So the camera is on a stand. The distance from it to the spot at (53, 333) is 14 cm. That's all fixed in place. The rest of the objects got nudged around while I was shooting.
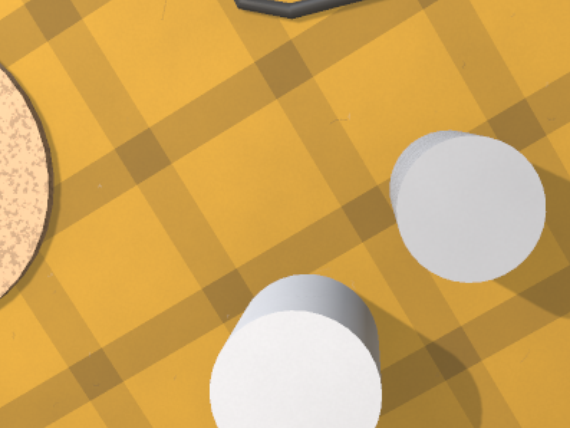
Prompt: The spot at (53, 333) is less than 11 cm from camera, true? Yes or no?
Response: no

